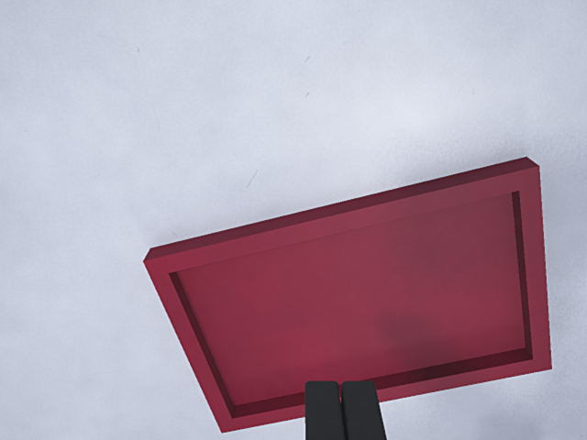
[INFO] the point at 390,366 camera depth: 0.223 m
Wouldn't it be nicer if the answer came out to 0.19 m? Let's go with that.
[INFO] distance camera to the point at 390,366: 0.223 m
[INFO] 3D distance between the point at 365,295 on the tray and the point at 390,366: 0.04 m
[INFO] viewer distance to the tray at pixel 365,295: 0.207 m
